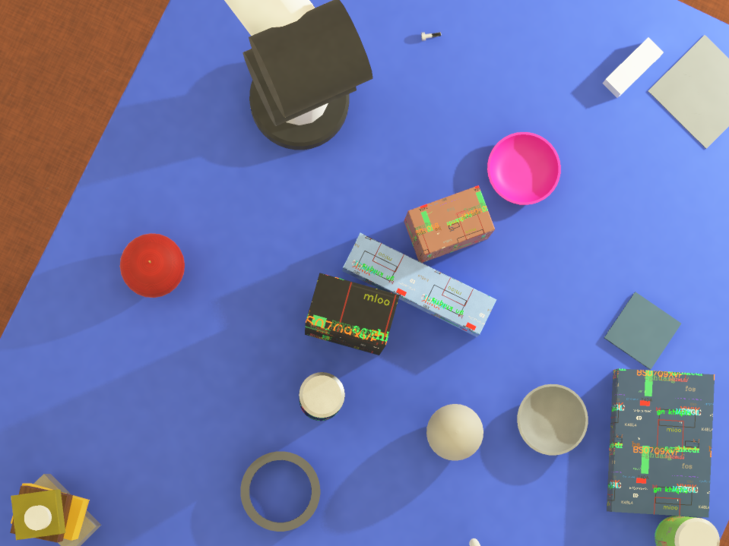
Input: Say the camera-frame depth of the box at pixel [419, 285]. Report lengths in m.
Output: 2.34
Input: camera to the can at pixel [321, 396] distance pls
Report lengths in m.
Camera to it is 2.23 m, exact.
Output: 2.23
